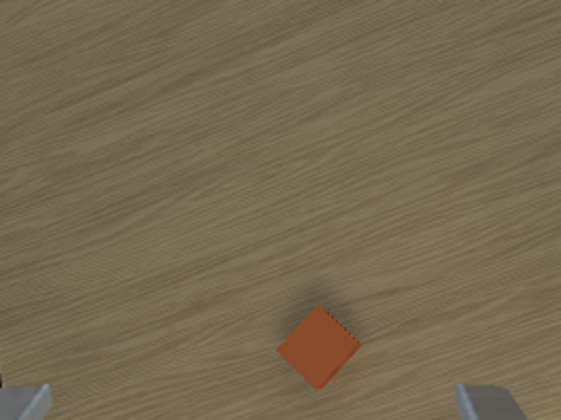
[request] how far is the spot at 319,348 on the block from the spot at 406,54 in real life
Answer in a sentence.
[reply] The spot at 319,348 on the block and the spot at 406,54 are 213 mm apart.
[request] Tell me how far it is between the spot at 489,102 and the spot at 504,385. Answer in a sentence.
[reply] Measured in 3D, the distance from the spot at 489,102 to the spot at 504,385 is 184 mm.
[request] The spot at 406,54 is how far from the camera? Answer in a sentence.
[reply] Seen from the camera, the spot at 406,54 lies at a depth of 449 mm.
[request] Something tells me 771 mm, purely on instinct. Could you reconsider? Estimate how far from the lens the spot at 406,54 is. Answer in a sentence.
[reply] The camera sees the spot at 406,54 at a depth of 449 mm.
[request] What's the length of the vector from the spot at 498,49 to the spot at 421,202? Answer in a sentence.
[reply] The Euclidean distance from the spot at 498,49 to the spot at 421,202 measures 117 mm.
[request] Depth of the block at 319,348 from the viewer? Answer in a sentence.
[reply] Measured from the camera, the block at 319,348 is 389 mm away.
